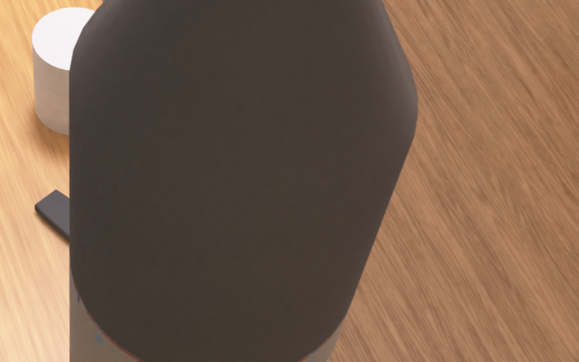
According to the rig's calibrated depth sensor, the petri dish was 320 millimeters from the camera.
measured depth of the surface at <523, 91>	1881 millimeters
